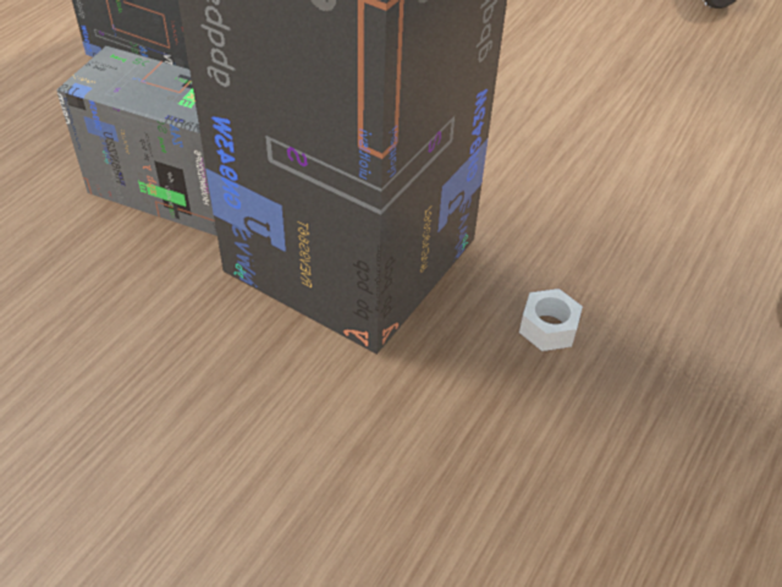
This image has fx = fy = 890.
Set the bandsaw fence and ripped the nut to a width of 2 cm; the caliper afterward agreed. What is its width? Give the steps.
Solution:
True size = 2.0 cm (from the question)
So the width is 2.0 cm.
